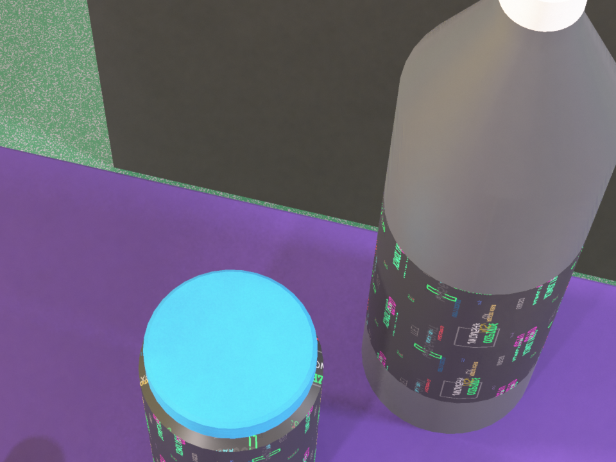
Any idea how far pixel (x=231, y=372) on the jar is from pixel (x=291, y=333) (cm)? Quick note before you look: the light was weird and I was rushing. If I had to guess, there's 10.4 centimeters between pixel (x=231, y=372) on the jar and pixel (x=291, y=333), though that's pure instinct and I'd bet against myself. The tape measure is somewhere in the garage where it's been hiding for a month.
3.1 centimeters
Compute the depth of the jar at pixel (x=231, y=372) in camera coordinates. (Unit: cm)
61.8 centimeters
